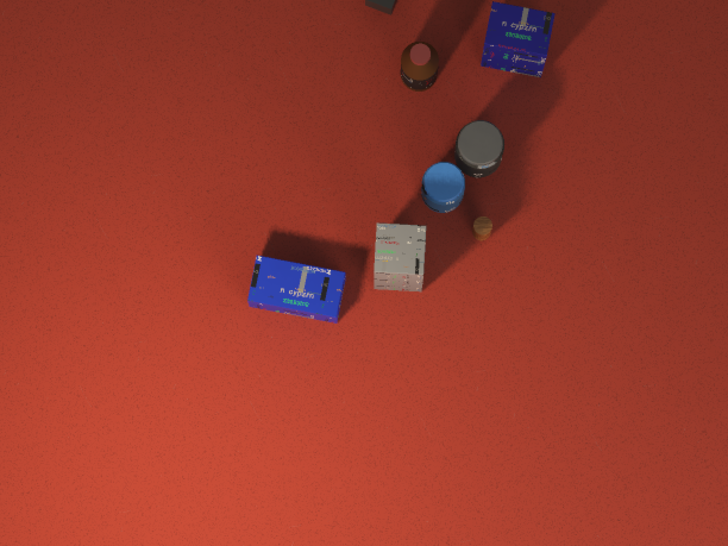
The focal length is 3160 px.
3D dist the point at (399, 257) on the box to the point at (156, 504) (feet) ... 1.7
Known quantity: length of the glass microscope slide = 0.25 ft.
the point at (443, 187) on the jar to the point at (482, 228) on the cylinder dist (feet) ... 0.3
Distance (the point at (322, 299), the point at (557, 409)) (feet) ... 1.3
